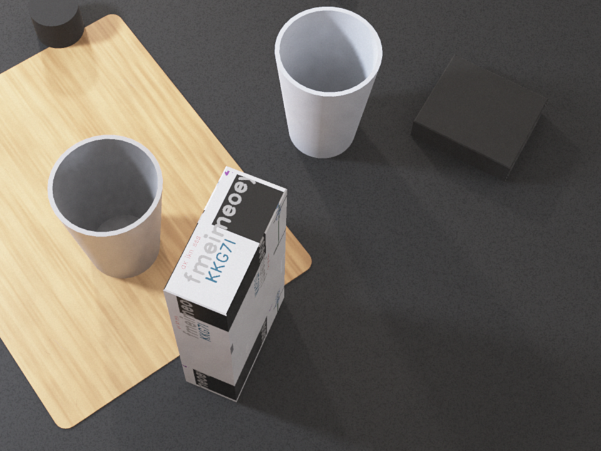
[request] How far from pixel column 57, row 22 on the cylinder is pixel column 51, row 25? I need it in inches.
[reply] ~0.2 inches.
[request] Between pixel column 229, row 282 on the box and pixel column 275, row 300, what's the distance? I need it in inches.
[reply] ~5.8 inches.
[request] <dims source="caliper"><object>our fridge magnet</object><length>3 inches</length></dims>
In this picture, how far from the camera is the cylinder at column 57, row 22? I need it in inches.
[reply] ~31.8 inches.
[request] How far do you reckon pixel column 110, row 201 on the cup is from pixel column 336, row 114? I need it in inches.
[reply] ~6.8 inches.
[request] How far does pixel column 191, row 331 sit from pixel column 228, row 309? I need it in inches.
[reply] ~2.3 inches.
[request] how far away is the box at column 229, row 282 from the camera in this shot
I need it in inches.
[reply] ~22.4 inches.
